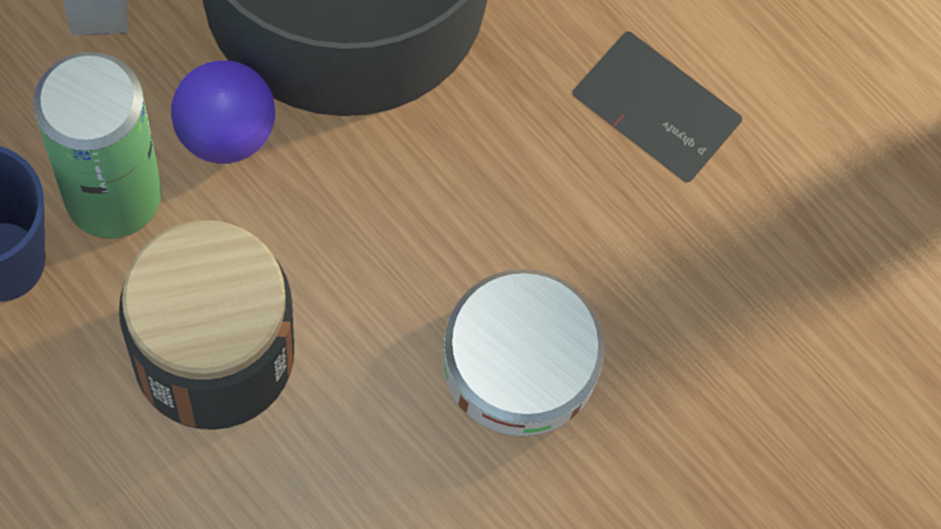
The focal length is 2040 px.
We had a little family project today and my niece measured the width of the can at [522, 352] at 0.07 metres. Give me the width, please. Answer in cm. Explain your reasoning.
Real size = 7.0 cm, as given
So the width is 7.0 cm.
